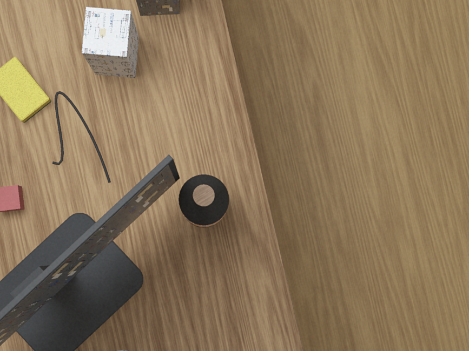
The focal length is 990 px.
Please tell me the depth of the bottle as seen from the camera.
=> 1.36 metres.
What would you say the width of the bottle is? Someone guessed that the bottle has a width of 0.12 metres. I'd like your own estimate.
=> 0.08 metres.
